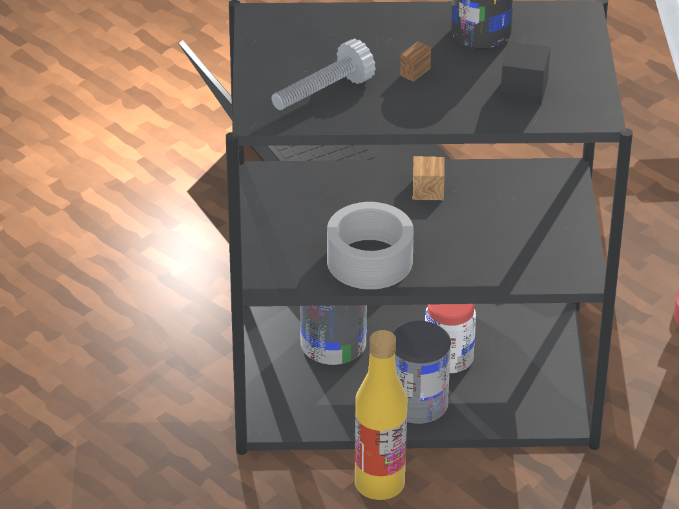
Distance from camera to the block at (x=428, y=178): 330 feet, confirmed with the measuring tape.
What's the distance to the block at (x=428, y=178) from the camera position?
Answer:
I think there's been a mix-up: it looks like 9.5 feet, not 330 feet.
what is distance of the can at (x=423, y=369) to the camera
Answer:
9.5 feet
